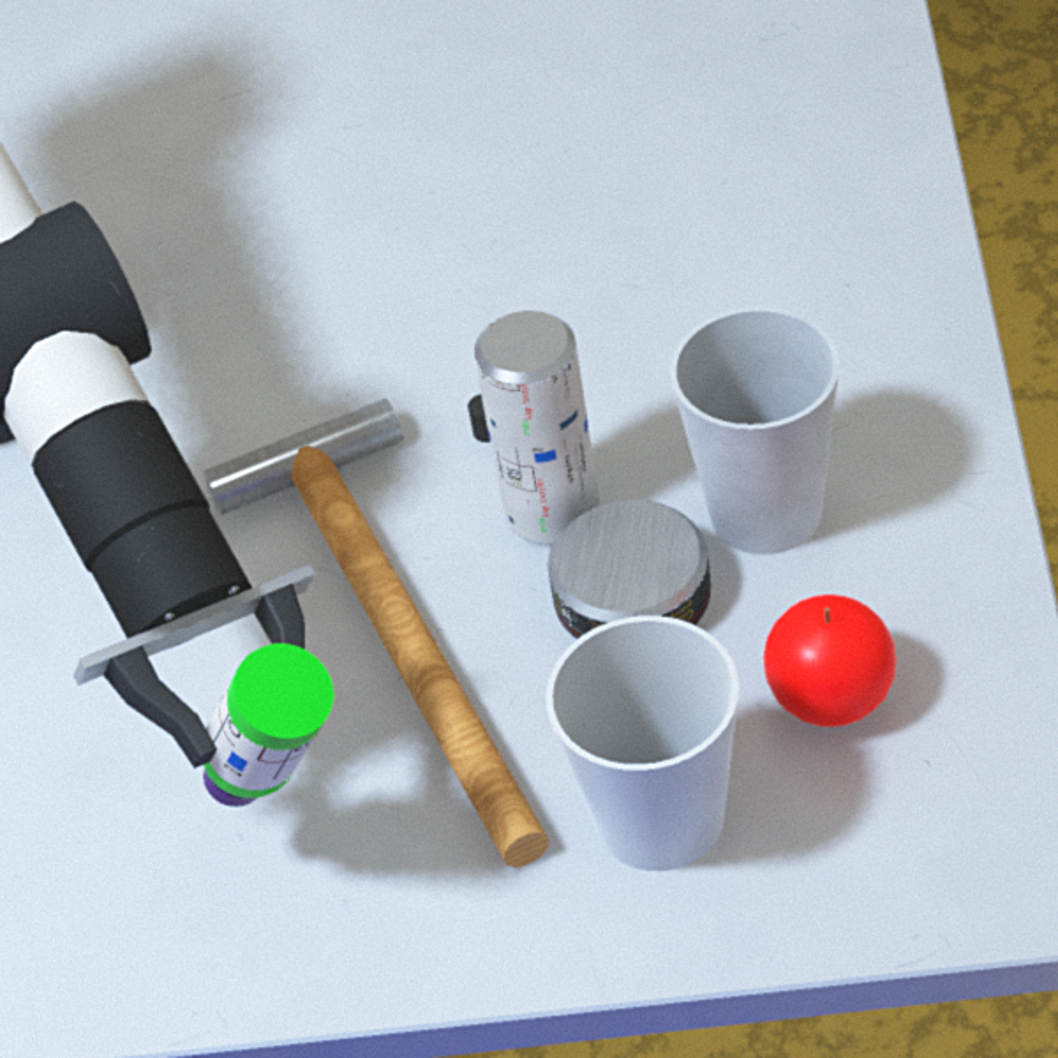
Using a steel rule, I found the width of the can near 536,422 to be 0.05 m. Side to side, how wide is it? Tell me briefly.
Width-wise, the can near 536,422 comes in at 0.05 m.

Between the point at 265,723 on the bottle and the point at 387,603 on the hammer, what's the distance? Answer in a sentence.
Measured in 3D, the distance from the point at 265,723 on the bottle to the point at 387,603 on the hammer is 0.23 m.

